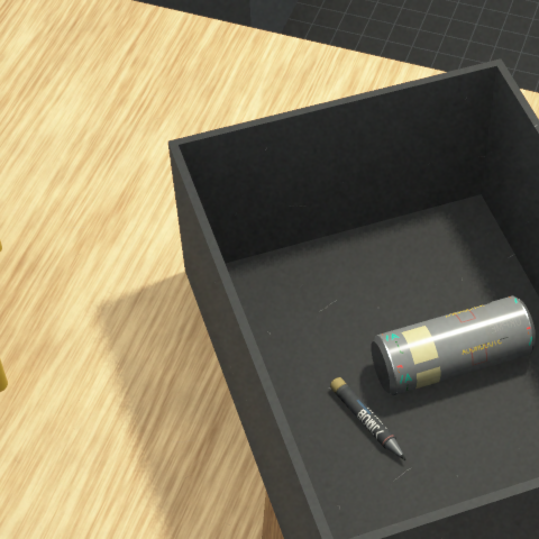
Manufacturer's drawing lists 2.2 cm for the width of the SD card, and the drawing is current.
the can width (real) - 5.2 cm
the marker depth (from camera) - 117 cm
